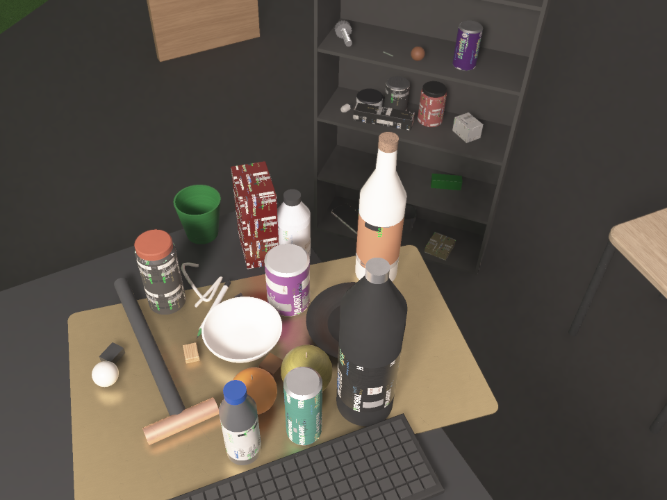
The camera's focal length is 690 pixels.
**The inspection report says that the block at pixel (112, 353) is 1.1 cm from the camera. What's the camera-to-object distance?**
About 1.105 m, going by the photo. Is 1.1 cm a typo?

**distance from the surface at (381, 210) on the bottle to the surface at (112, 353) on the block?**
0.487 m

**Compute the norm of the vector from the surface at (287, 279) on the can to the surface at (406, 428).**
0.295 m

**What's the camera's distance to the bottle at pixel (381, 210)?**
1.097 m

